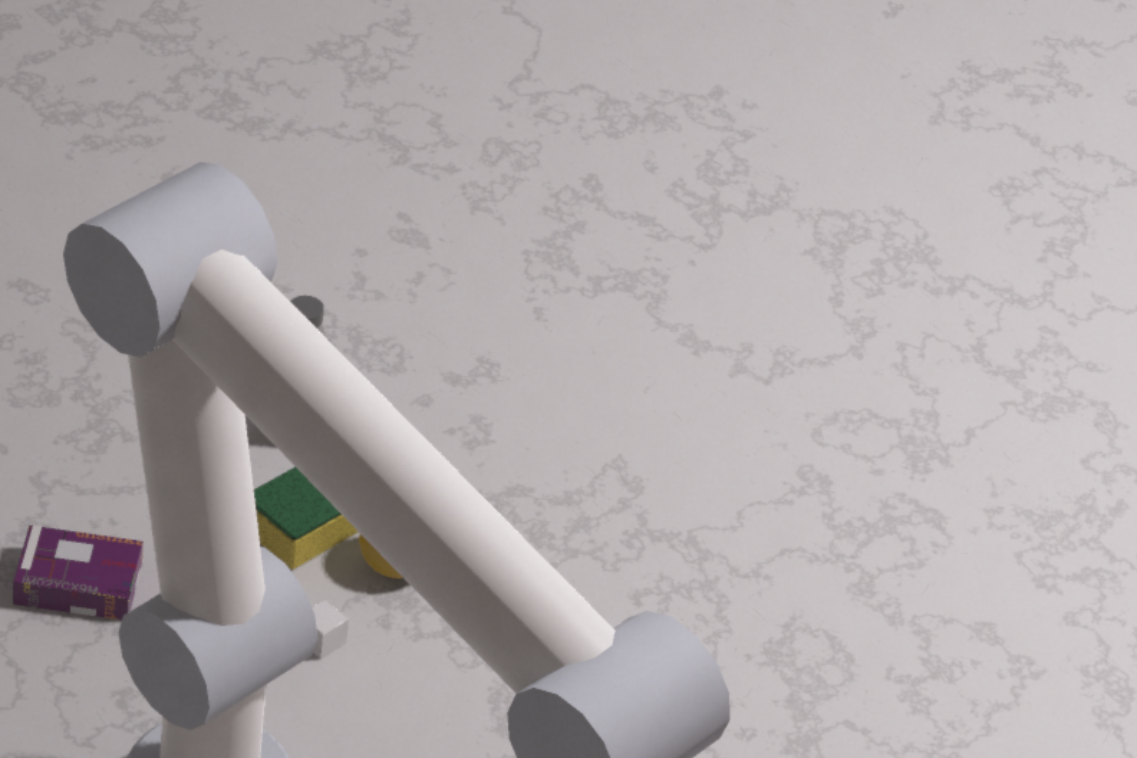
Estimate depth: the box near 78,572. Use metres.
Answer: 2.97 m.
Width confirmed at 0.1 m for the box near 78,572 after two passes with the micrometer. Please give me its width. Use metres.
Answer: 0.1 m.
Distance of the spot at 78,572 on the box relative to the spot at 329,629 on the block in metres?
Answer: 0.22 m.
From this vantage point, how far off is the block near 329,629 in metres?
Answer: 3.03 m.
